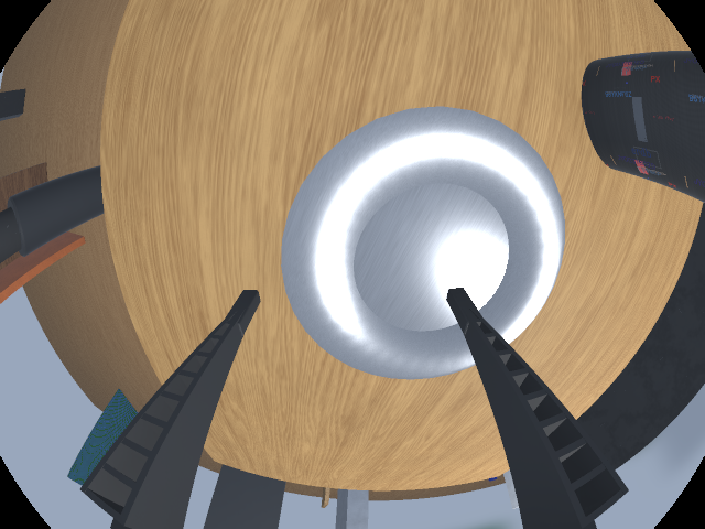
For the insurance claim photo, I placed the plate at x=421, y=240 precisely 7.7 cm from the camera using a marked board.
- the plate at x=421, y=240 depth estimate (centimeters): 7.7
